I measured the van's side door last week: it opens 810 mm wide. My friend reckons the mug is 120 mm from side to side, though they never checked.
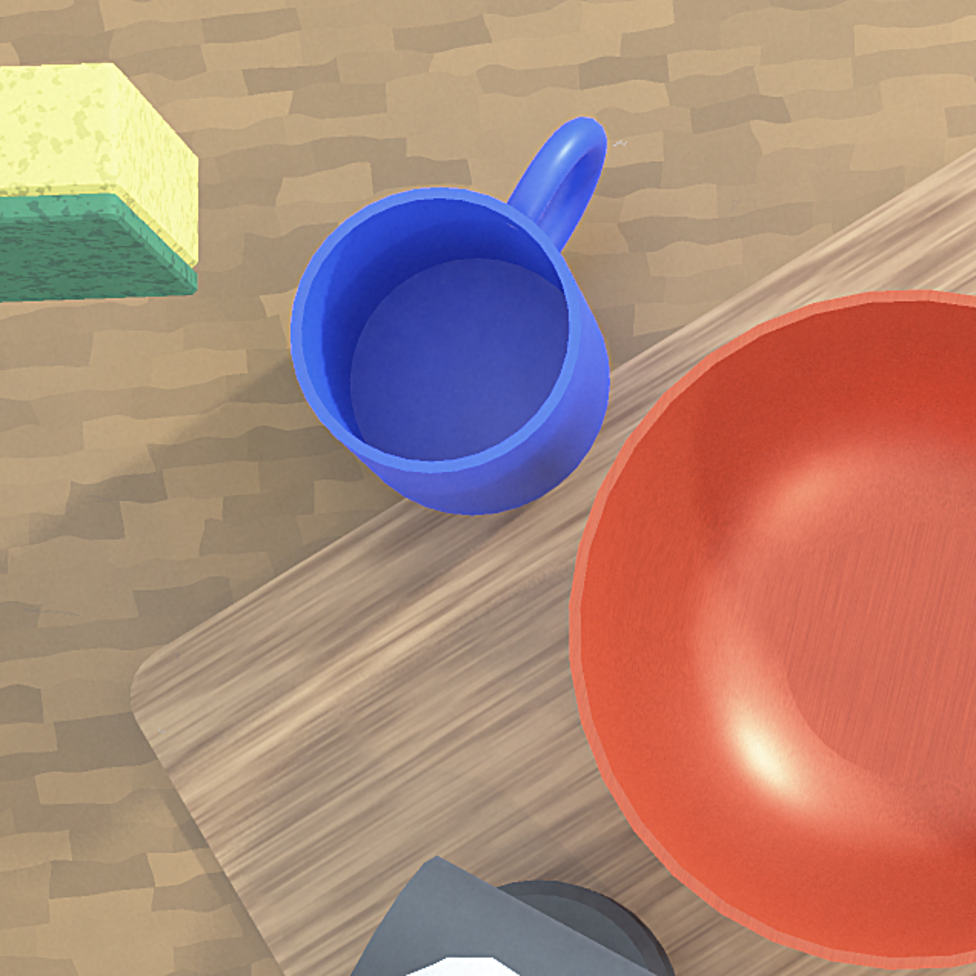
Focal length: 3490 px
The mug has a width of 79 mm.
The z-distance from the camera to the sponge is 784 mm.
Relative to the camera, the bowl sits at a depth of 973 mm.
